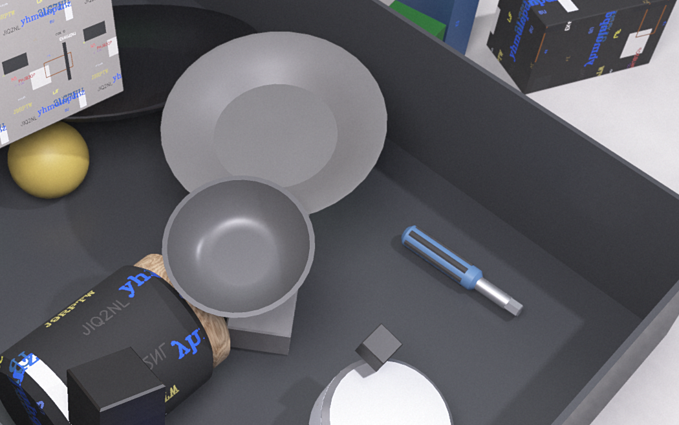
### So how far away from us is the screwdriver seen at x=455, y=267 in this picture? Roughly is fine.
75 cm

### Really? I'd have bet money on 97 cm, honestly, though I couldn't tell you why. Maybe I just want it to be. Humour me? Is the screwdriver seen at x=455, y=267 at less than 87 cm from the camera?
yes

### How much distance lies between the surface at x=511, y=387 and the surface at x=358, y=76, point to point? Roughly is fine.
23 cm

